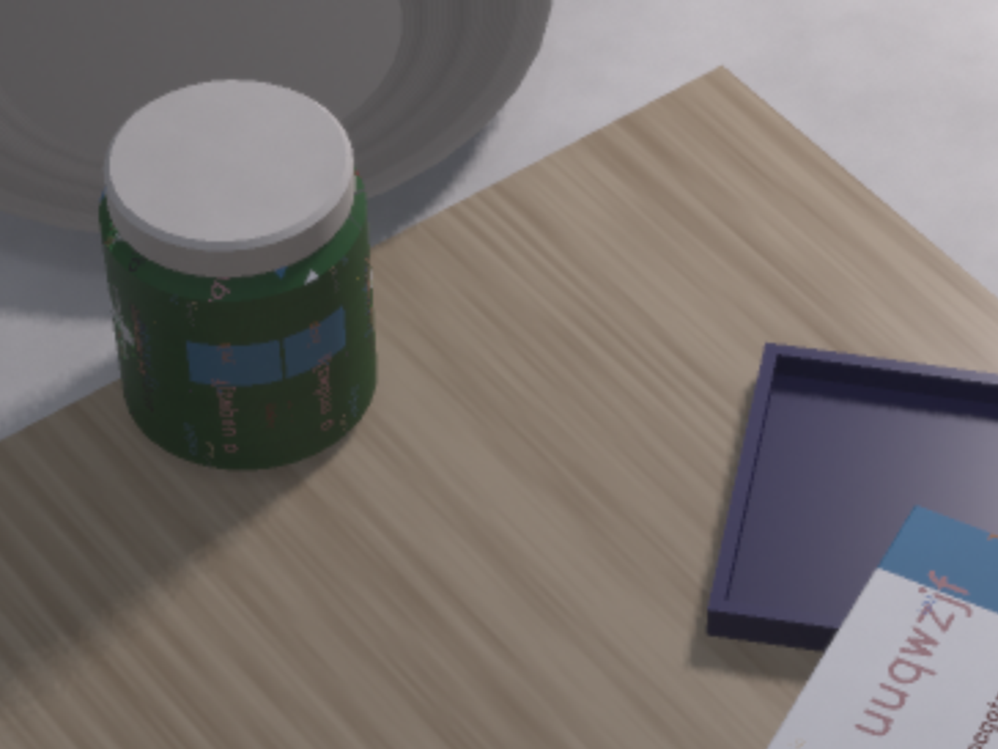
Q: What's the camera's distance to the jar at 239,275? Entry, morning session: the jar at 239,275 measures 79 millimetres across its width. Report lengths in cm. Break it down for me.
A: Real size ≈ 7.9 cm, as given
Edges: (112, 293), (369, 256)
Size in the image = sqrt((369 - 112)^2 + (293 - 256)^2) = 260 px
Focal length ≈ 3580 px
Distance from the camera = focal length * real size / size in the image = 3580 * 7.9 / 260 = 108.8 cm
